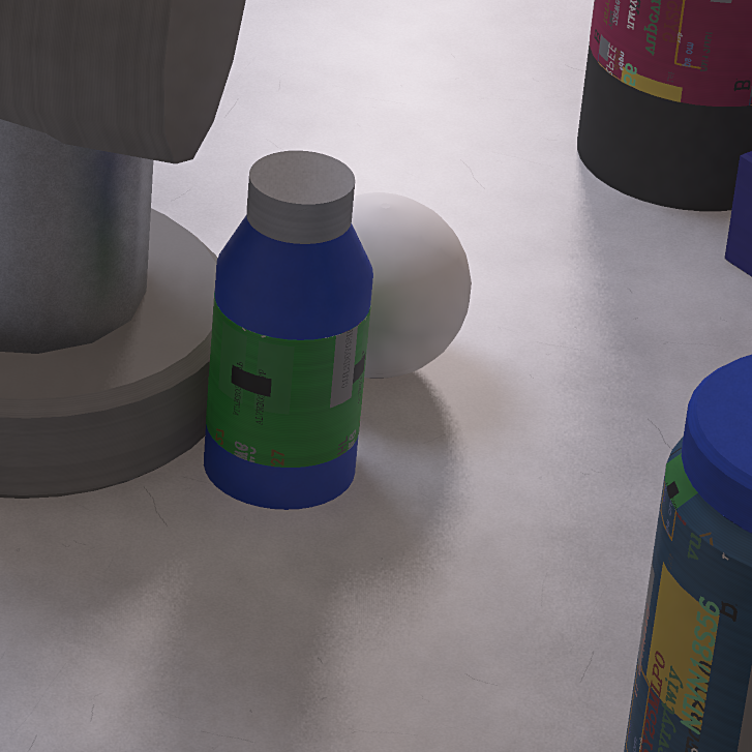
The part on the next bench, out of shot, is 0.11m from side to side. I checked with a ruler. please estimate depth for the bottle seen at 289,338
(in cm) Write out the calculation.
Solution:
Actual size ~ 4.4 cm
Endpoints: (213, 324), (367, 335)
Apparent size = sqrt((367 - 213)**2 + (335 - 324)**2) = 154 px
Focal length ~ 3720 px
Distance from the camera = focal length * actual size / apparent size = 3720 * 4.4 / 154 = 106.3 cm
